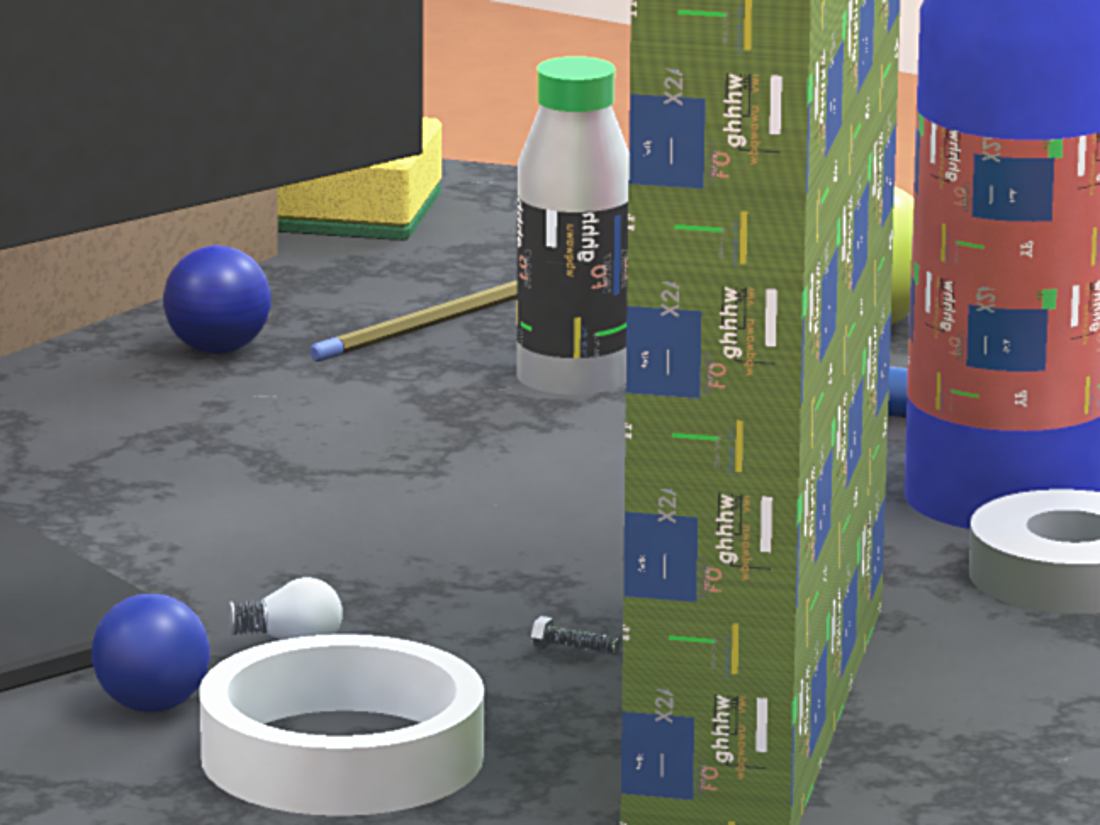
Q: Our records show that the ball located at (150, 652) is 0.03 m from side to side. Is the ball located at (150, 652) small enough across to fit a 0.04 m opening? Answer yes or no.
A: Yes
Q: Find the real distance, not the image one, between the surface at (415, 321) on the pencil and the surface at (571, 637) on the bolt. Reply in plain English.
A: The surface at (415, 321) on the pencil and the surface at (571, 637) on the bolt are 0.25 m apart.
